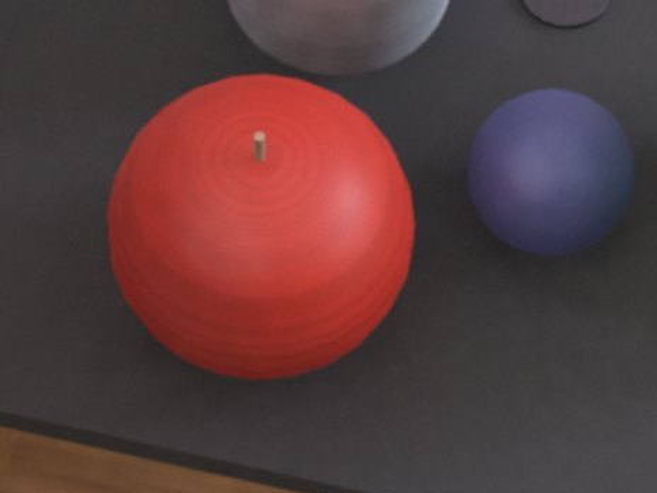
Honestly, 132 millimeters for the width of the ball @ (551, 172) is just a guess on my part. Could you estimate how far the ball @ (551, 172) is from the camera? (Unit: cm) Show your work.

True size ≈ 4.2 cm
Endpoints: (492, 230), (609, 113)
Apparent size = √((609 − 492)² + (230 − 113)²) = 165 px
Focal length ≈ 4080 px
Depth = focal length × true size ÷ apparent size = 4080 × 4.2 ÷ 165 = 103.9 cm
